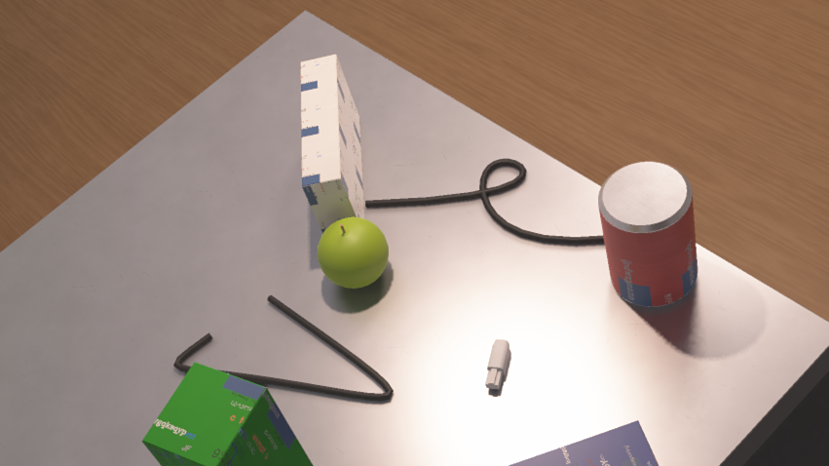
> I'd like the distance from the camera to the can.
970 millimetres
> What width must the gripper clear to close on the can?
72 millimetres
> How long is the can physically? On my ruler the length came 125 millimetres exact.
125 millimetres
